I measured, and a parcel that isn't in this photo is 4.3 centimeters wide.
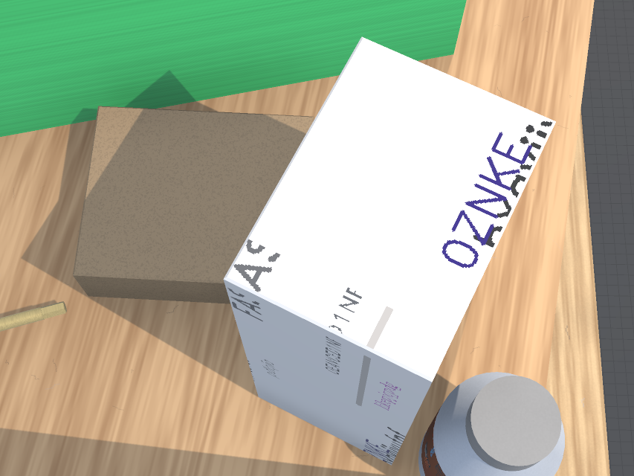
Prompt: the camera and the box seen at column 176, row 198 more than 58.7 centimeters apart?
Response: No

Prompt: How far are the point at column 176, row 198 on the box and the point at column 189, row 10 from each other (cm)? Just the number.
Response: 8

